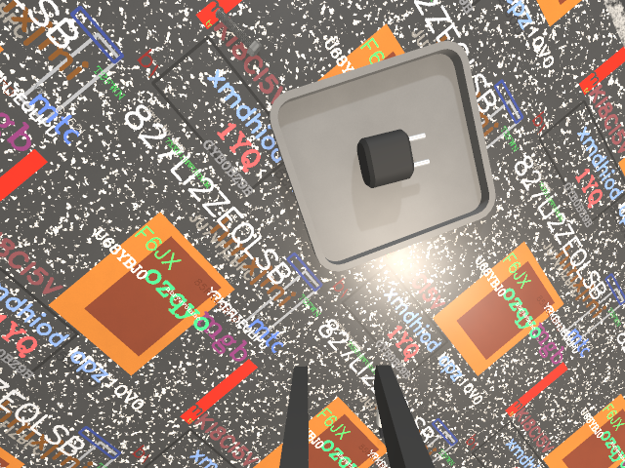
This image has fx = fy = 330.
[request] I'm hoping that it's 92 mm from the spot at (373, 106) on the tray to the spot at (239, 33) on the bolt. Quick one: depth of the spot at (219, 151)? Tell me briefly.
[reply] The depth at the spot at (219, 151) is 233 mm.
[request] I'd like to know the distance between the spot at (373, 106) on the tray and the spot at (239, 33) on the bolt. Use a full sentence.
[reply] A straight line from the spot at (373, 106) on the tray to the spot at (239, 33) on the bolt would be 104 mm long.
